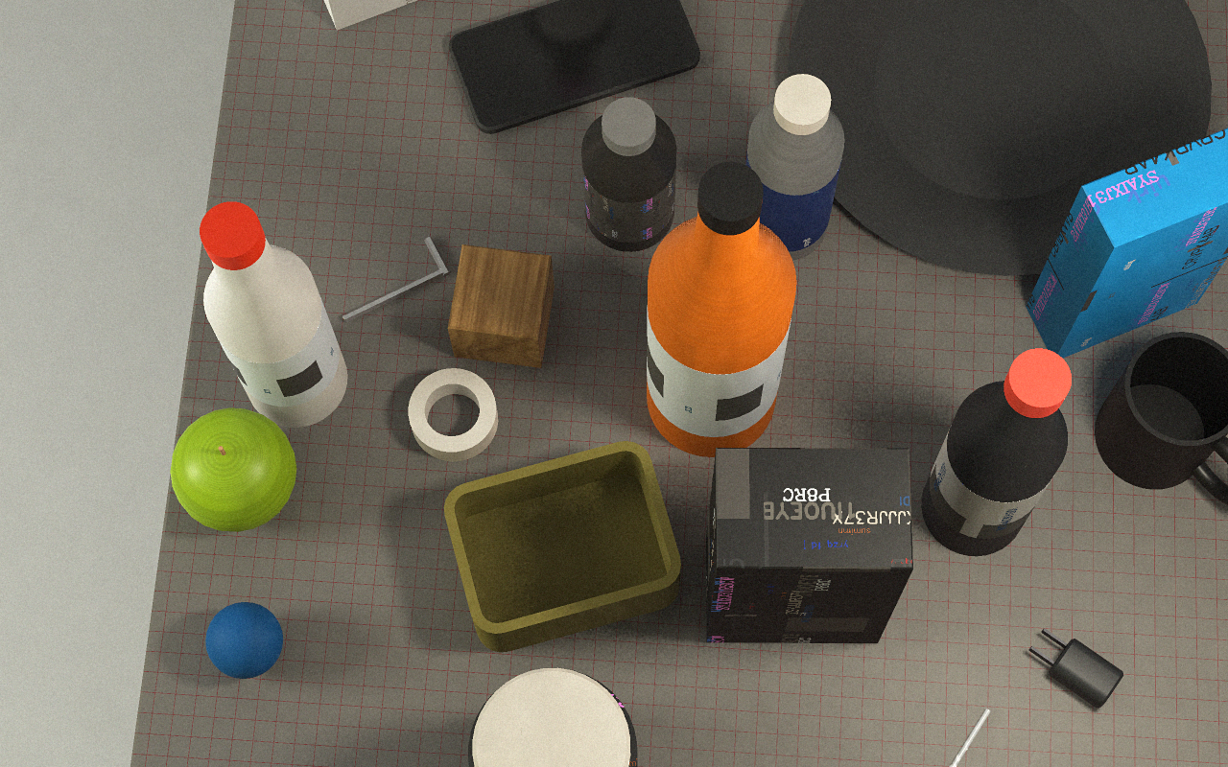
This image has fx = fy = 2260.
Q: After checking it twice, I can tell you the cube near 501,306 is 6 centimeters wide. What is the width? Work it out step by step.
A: Real span = 6.0 cm (given)
There's nothing to calculate: the width is 6.0 cm.
